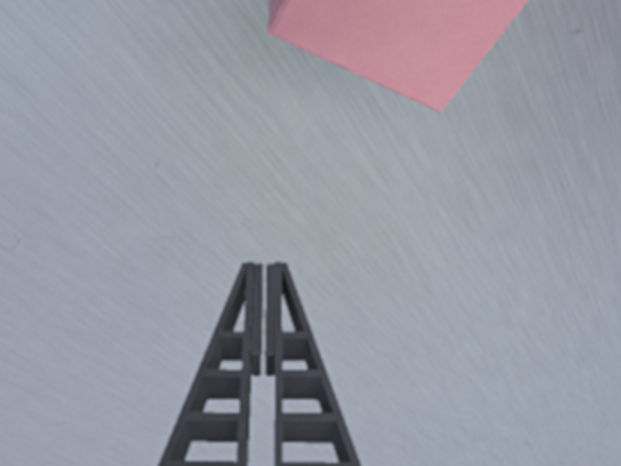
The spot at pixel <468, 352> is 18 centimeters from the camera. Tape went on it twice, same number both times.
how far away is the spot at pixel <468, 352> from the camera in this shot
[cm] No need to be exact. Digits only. 18
